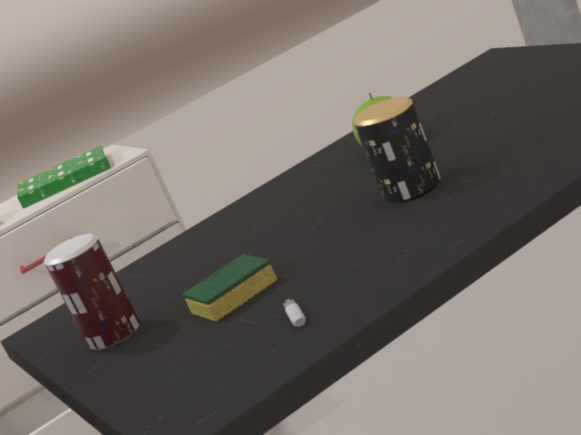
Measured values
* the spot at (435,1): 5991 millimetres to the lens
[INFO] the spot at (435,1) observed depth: 5991 millimetres
